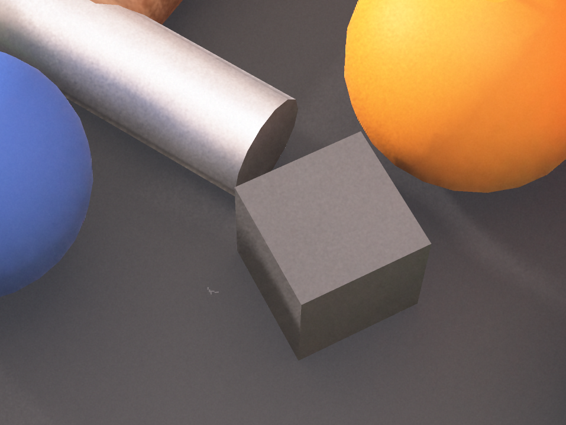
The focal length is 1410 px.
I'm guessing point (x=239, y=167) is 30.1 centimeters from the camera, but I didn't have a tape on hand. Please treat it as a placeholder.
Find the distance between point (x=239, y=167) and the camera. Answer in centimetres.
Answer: 32.2 centimeters.
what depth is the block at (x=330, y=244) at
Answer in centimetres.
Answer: 30.1 centimeters.
